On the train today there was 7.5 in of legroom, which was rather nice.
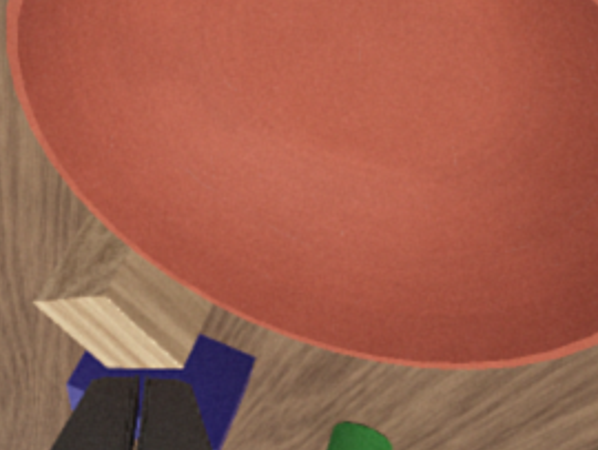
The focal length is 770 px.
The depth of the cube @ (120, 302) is 11 in.
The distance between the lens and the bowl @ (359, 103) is 8 in.
